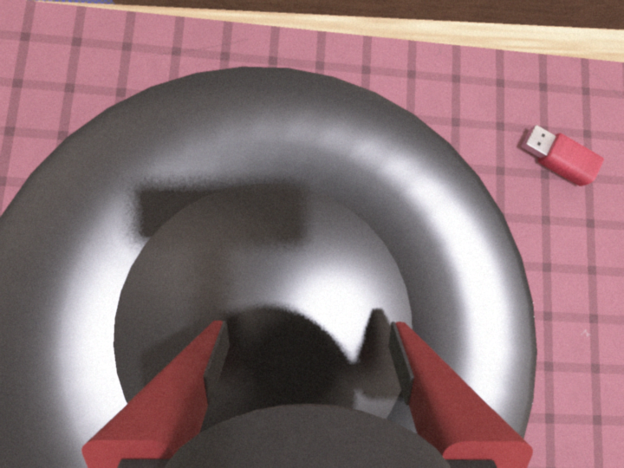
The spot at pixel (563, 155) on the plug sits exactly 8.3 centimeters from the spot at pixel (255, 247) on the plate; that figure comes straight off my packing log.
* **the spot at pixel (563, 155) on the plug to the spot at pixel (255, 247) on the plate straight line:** 8.3 centimeters
